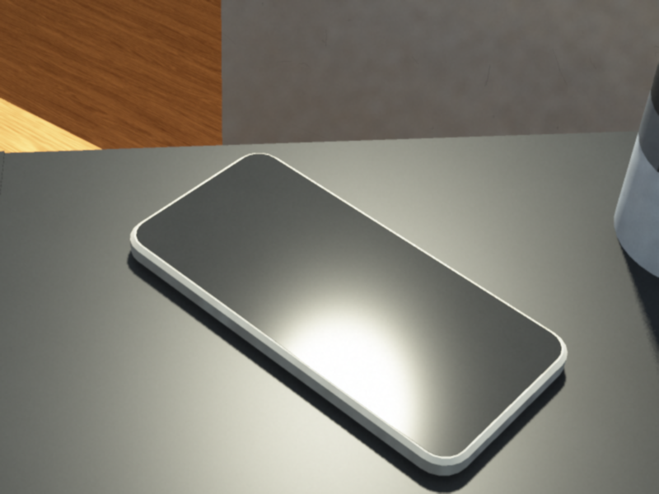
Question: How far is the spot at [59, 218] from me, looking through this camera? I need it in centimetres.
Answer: 43.9 centimeters

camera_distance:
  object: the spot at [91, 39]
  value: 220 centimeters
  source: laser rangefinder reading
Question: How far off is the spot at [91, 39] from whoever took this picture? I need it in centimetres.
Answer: 220 centimeters

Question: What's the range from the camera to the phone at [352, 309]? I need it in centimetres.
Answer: 37.5 centimeters

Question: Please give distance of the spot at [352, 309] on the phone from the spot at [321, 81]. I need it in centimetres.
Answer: 84.9 centimeters

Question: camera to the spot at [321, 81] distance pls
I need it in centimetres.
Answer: 120.4 centimeters

